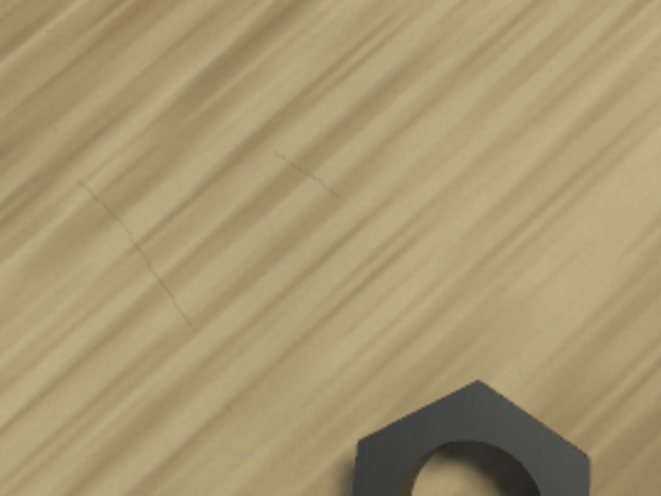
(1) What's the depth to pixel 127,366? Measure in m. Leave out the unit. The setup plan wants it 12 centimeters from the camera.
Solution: 0.159
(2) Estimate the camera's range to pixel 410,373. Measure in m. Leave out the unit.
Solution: 0.148
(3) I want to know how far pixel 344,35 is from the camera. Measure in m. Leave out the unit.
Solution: 0.161
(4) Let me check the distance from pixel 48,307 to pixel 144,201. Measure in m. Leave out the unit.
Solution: 0.023
